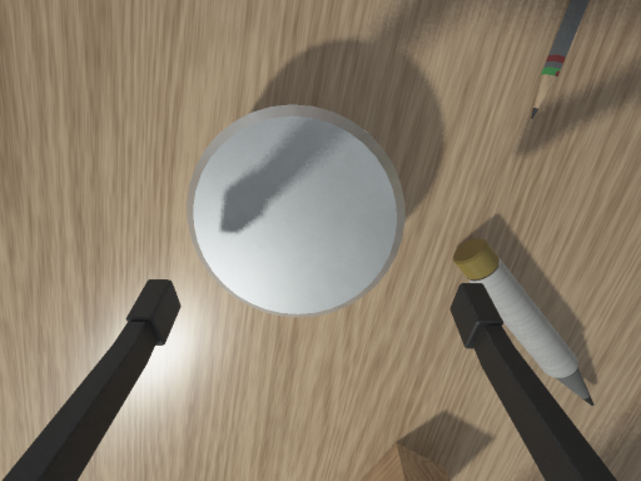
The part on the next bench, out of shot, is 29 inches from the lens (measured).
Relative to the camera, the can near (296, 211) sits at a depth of 5 inches.
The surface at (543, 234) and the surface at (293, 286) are 5 inches apart.
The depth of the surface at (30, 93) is 6 inches.
